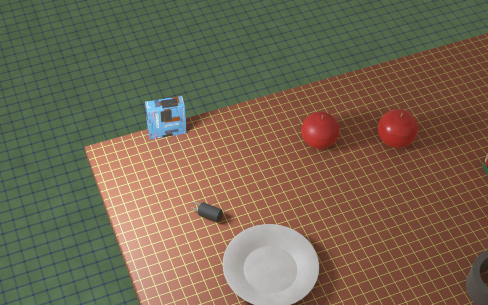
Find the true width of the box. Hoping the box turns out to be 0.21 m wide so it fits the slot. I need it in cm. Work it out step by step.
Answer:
Depth: about 157.7 cm
Edge pixels: (146, 120), (185, 114)
Size in pixels = sqrt((185 - 146)^2 + (120 - 114)^2) = 39 px
Focal length: about 820 px
True size = depth * size in pixels / focal length = 157.7 * 39 / 820 = 7.5 cm
